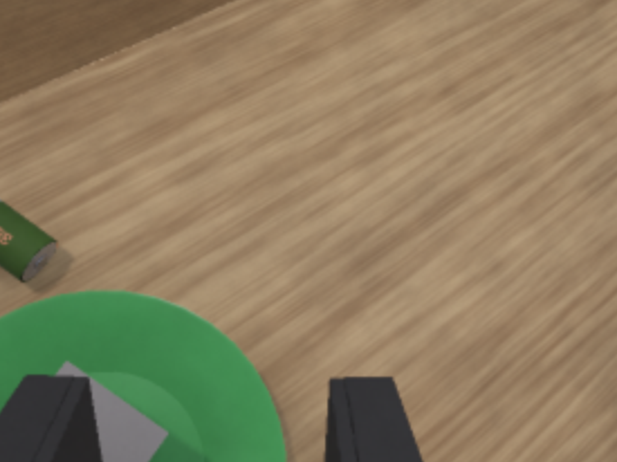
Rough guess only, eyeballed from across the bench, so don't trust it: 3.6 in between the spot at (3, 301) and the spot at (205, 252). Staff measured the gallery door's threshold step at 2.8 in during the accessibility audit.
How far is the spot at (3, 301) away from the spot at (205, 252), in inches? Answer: 4.1 in
